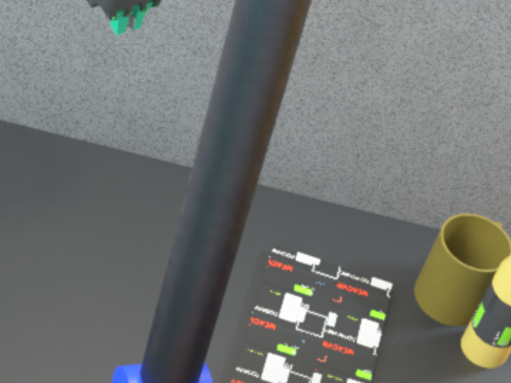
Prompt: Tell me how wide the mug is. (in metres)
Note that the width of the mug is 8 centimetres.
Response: 0.08 m

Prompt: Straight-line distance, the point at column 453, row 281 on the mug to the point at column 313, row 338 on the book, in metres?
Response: around 0.18 m

